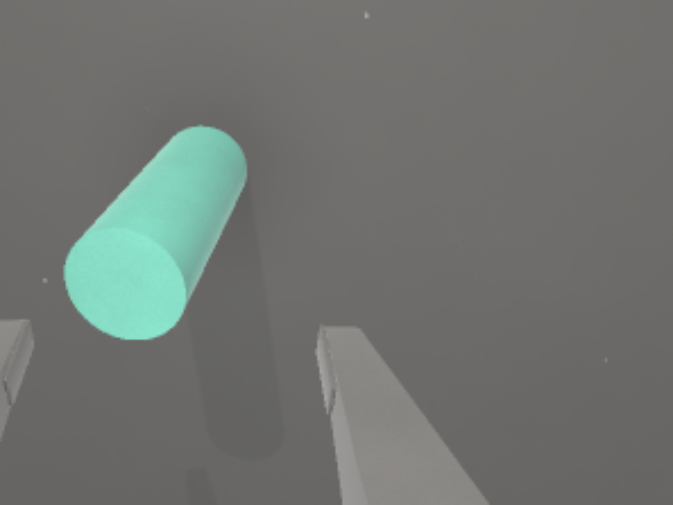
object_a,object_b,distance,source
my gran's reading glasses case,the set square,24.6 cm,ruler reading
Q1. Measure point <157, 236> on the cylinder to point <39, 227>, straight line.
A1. 12.3 cm

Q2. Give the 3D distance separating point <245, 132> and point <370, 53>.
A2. 5.1 cm

